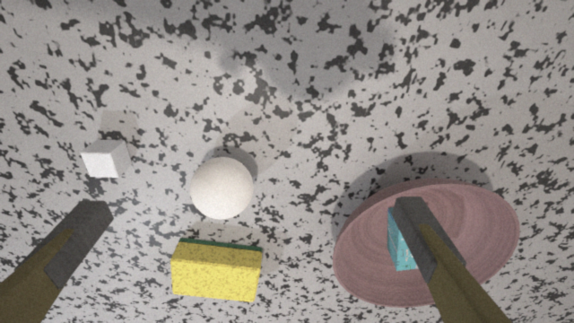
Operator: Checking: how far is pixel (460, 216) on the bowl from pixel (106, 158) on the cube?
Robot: Roughly 14 in.
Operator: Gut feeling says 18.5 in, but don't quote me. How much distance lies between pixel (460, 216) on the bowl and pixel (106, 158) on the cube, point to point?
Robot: Roughly 14 in.
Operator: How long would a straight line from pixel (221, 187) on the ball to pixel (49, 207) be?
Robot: Roughly 8.9 in.
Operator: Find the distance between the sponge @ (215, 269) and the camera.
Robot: Roughly 11.8 in.
